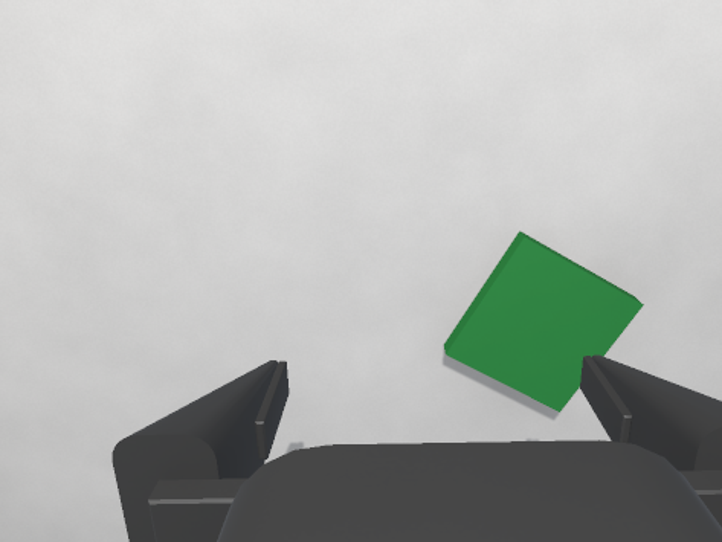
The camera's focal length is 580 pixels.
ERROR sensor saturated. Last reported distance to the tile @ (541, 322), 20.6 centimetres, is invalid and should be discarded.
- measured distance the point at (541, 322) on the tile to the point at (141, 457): 14.5 centimetres.
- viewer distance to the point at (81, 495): 24.9 centimetres.
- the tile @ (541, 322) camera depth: 20.5 centimetres.
